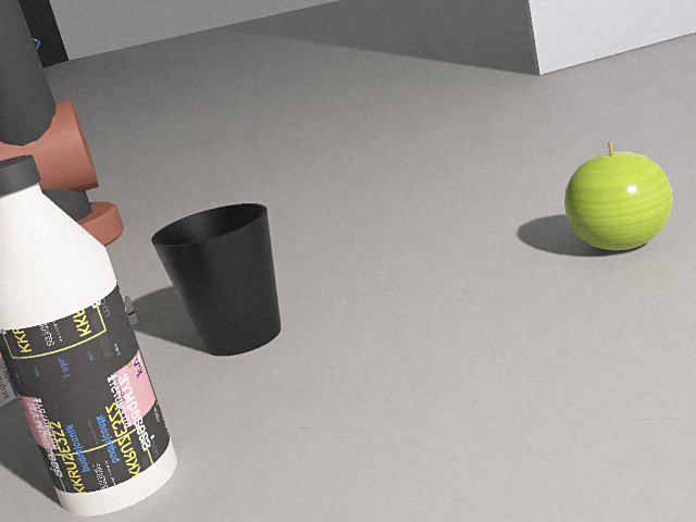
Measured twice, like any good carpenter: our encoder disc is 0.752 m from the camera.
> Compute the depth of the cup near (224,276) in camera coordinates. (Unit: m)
0.606 m
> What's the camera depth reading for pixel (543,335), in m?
0.554 m
